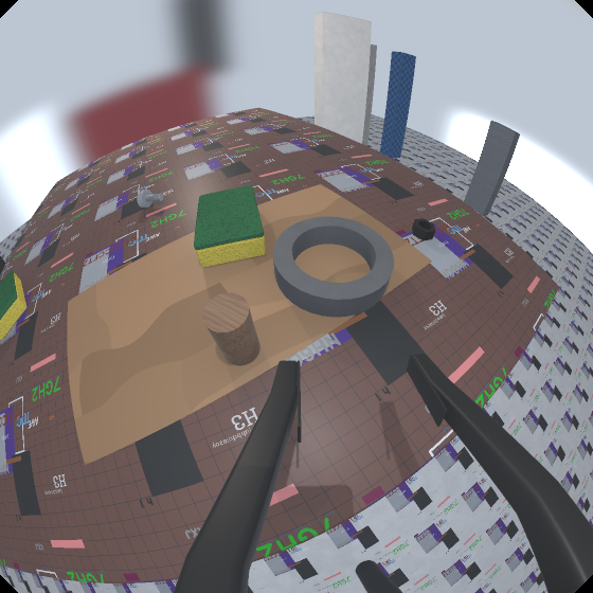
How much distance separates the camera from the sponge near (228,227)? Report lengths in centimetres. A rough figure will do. 24 cm
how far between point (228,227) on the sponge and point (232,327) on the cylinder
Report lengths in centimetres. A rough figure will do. 13 cm
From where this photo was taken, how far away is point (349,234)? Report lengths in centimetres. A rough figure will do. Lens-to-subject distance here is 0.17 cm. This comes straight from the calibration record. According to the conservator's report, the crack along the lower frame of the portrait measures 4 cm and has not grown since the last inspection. 0.17 cm can't be right. It looks like about 25 cm.
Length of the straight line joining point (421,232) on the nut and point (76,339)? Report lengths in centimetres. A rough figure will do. 40 cm
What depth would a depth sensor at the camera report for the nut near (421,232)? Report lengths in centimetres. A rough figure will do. 26 cm
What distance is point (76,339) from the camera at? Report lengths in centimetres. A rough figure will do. 19 cm
